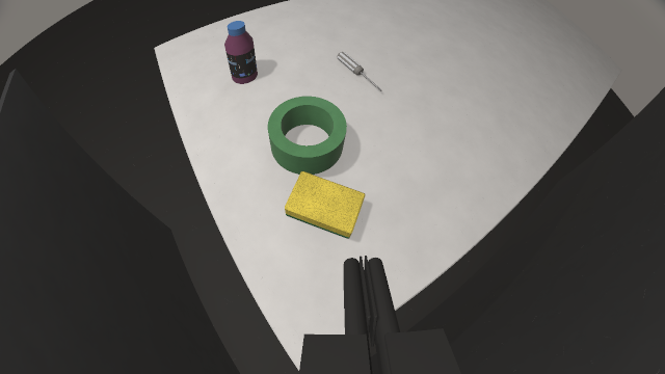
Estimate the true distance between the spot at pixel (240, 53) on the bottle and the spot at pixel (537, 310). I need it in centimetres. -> about 77.7 centimetres
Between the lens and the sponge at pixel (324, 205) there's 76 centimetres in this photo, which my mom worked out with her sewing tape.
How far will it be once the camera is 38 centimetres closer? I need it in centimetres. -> 38 centimetres
